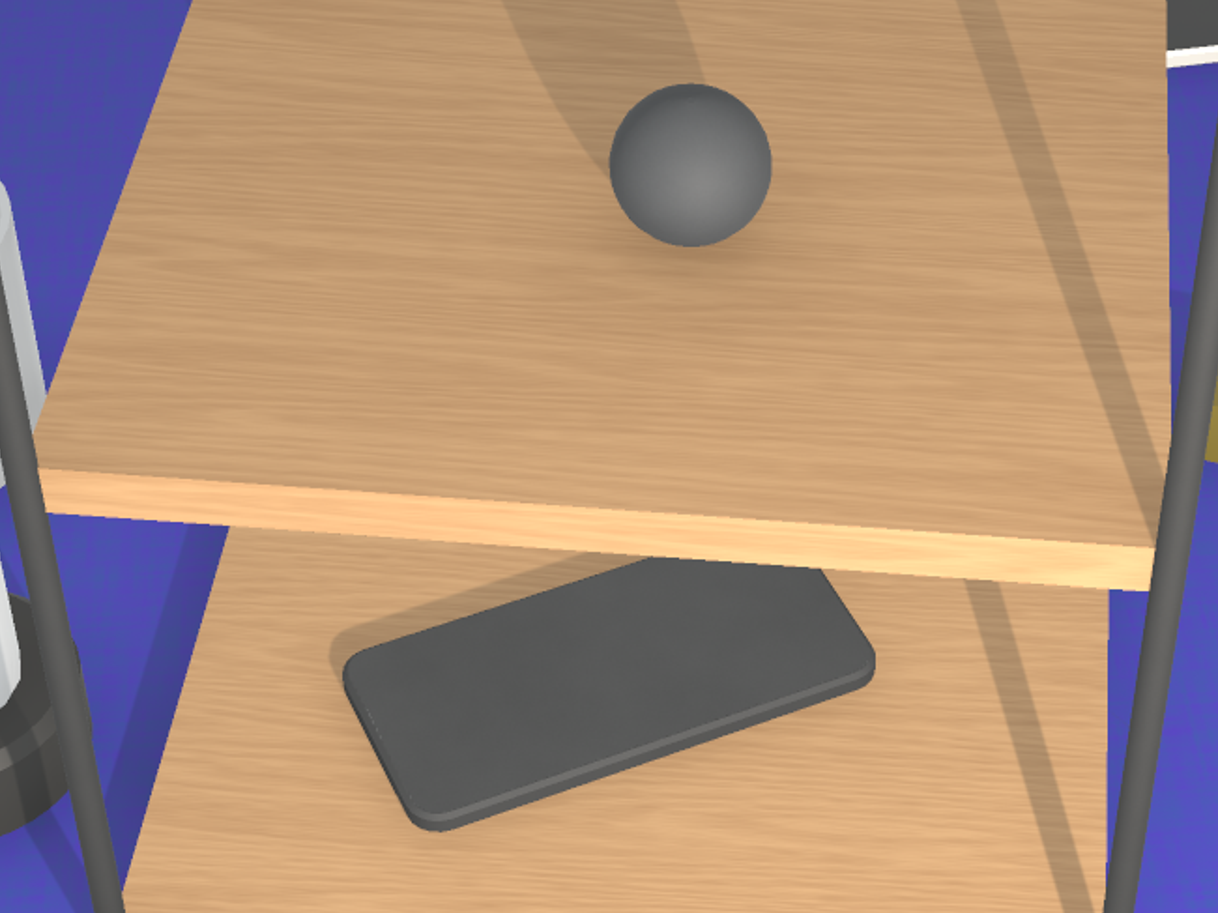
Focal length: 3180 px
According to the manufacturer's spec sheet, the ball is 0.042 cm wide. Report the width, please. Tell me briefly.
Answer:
0.042 cm can't be right. It looks like about 0.042 m.
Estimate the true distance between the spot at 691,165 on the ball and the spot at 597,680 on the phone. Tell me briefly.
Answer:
About 0.21 m, straight-line.
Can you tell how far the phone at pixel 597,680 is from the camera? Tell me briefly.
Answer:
That's 0.963 m.
